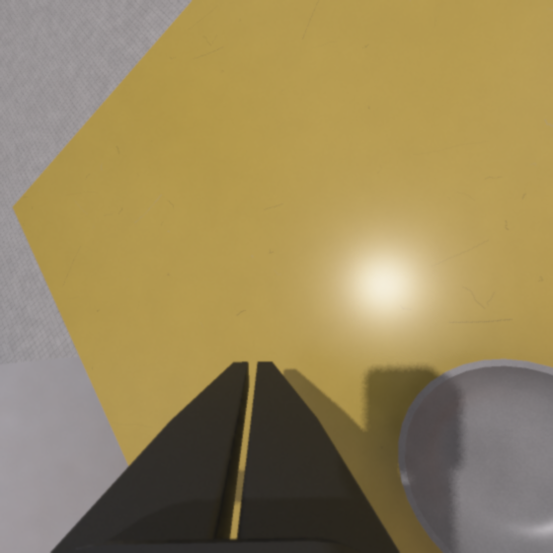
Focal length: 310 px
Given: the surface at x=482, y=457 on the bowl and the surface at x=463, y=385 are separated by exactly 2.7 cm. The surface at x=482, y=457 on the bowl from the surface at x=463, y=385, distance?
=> 2.7 cm
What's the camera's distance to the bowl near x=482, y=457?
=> 11.4 cm
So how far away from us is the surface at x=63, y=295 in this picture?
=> 20.5 cm
